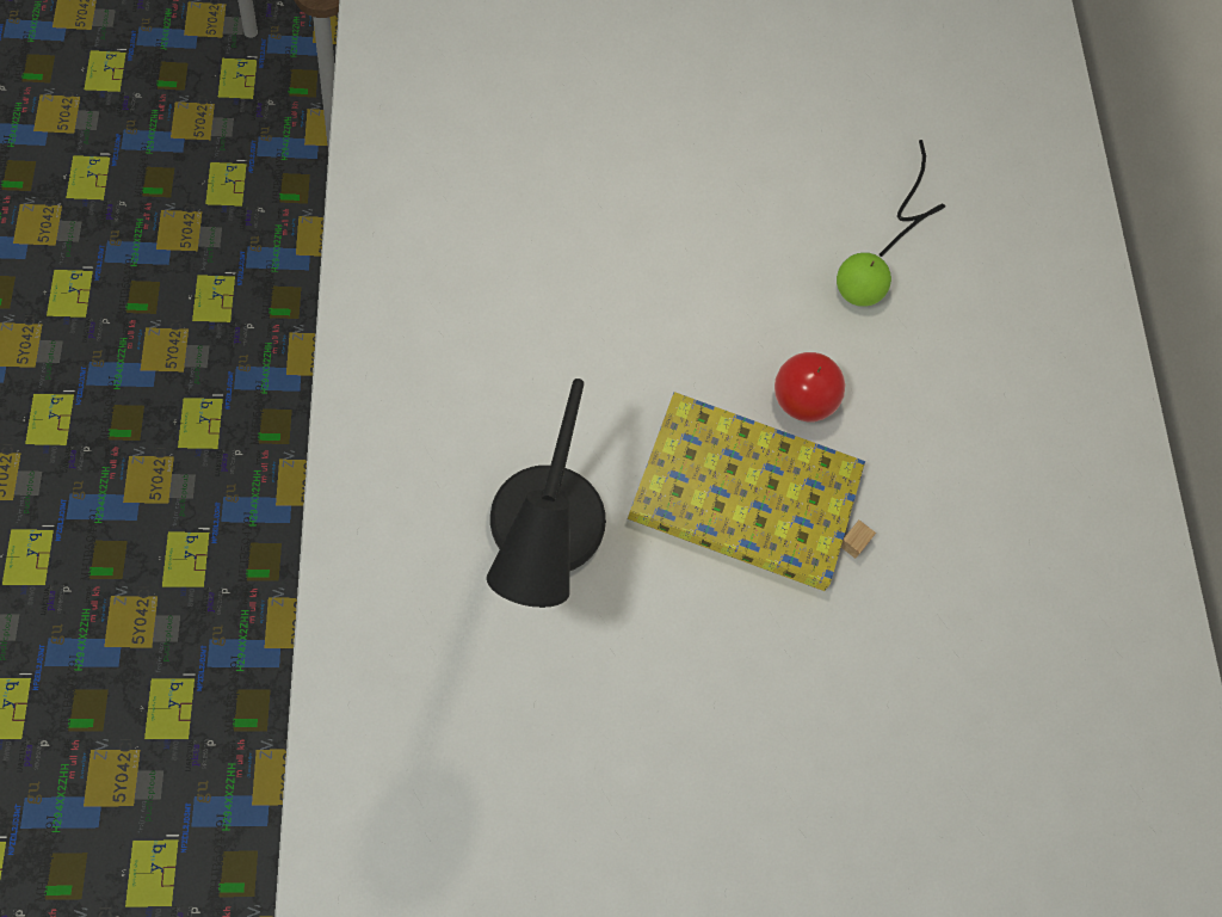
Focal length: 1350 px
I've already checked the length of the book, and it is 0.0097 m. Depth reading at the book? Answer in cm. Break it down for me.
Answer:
0.0097 m can't be right, so I'll go by the picture.
Physical size ≈ 23.8 cm
Edges: (651, 455), (845, 526)
Size in the image = √((845 − 651)² + (526 − 455)²) = 207 px
Depth = focal length × physical size / size in the image = 1350 × 23.8 / 207 = 155.2 cm
